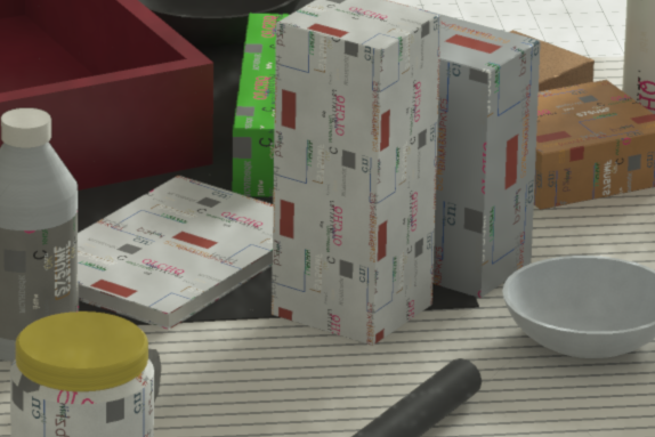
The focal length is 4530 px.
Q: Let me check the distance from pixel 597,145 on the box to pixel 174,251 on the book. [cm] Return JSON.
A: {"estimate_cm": 30}
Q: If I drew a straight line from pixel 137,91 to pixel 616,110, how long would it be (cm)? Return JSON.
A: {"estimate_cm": 33}
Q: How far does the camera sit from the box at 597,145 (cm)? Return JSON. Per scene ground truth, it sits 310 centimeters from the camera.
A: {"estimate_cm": 310}
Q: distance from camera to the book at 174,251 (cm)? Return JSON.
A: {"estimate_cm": 300}
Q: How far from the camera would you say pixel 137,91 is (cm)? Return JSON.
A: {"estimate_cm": 310}
